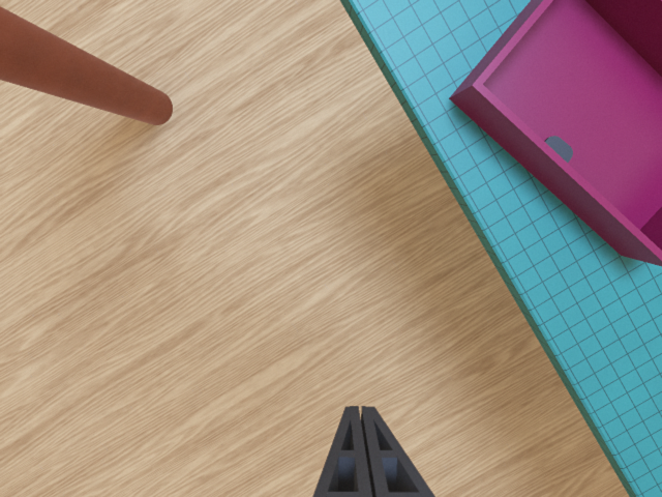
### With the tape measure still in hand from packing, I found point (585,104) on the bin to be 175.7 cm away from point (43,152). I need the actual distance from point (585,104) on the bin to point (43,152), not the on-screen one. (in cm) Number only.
175.7

